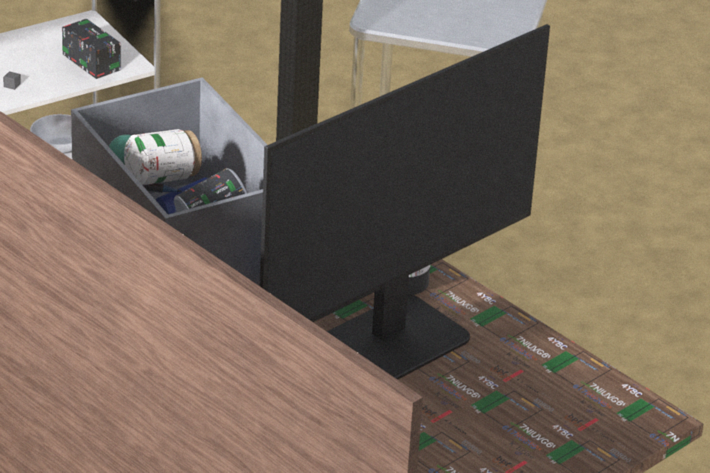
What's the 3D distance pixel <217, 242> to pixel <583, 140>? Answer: Around 8.2ft
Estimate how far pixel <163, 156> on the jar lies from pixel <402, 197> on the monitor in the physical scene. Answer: Around 1.5ft
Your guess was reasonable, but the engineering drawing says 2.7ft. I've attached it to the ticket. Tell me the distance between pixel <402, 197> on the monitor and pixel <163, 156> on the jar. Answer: 2.7ft
